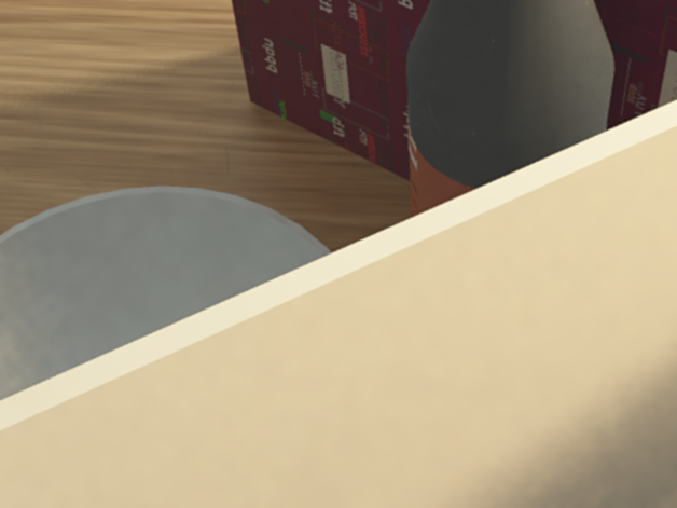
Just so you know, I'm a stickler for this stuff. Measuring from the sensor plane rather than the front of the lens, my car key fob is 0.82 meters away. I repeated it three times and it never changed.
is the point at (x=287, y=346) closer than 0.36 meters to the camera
Yes
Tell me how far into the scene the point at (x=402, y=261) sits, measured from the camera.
0.227 meters
